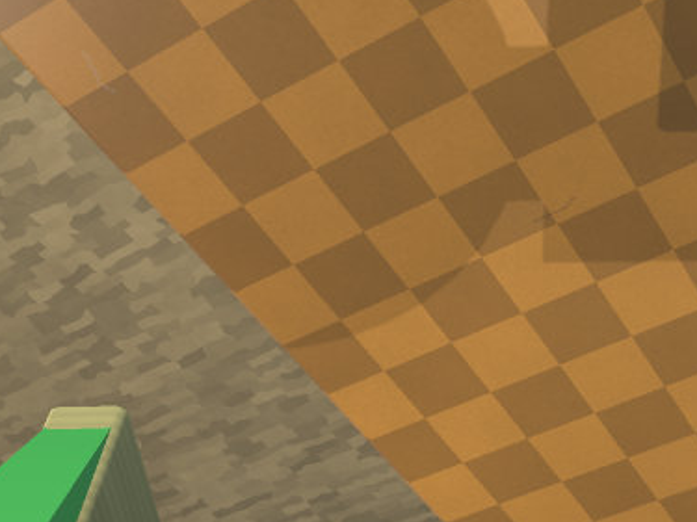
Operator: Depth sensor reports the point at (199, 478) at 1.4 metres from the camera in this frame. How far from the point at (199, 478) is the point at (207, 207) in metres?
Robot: 1.26 metres.
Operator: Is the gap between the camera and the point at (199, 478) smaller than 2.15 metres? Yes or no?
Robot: Yes.
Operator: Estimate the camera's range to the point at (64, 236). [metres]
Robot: 1.17 metres.
